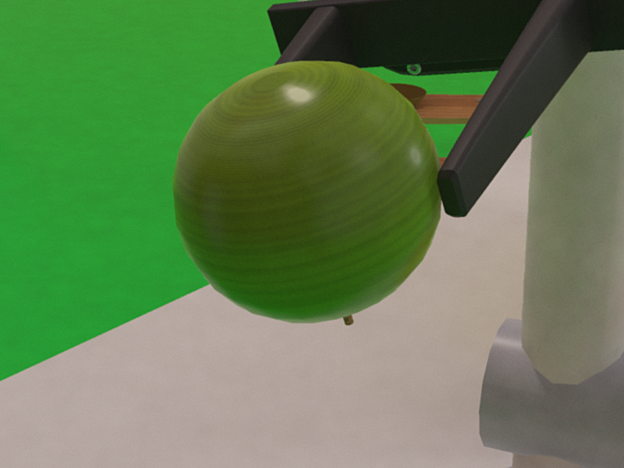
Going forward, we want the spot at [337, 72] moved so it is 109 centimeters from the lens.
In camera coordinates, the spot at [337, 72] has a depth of 34 centimeters.
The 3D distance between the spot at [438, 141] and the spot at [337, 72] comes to 326 centimeters.
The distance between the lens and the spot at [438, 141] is 358 centimeters.
